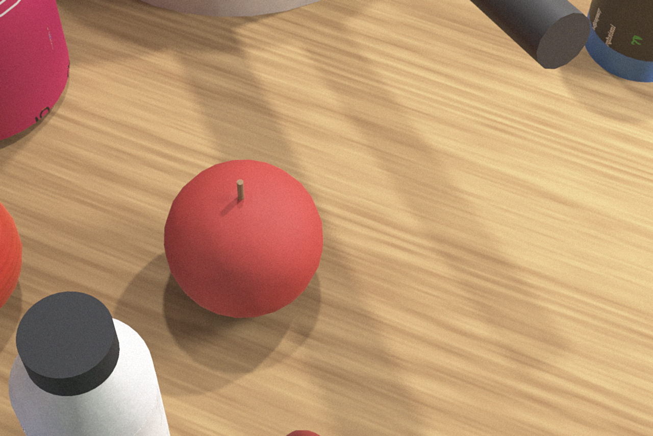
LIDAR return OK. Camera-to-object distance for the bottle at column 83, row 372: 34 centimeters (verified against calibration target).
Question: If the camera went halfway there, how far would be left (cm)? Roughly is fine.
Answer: 17

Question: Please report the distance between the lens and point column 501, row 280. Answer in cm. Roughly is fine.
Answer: 48

